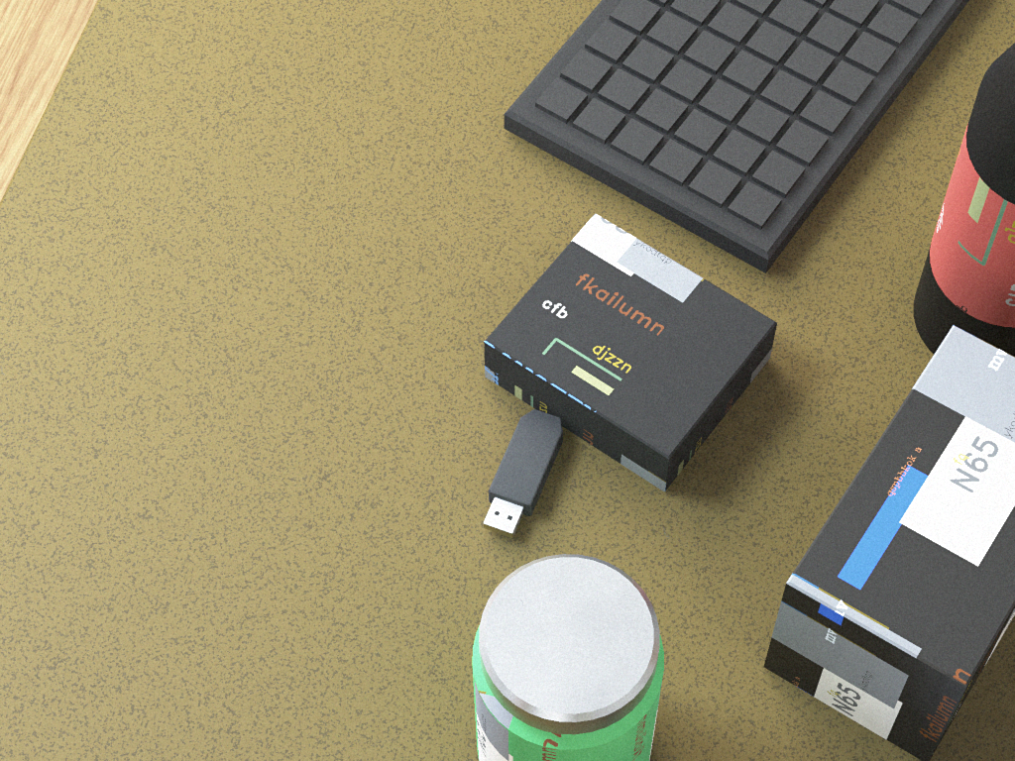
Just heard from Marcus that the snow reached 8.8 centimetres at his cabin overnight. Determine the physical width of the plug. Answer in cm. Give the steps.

Distance ≈ 78.8 cm
Endpoints: (500, 463), (544, 482)
Span in the image = √((544 − 500)² + (482 − 463)²) = 48 px
Focal length ≈ 2060 px
True span = distance × span in the image ÷ focal length = 78.8 × 48 ÷ 2060 = 1.8 cm
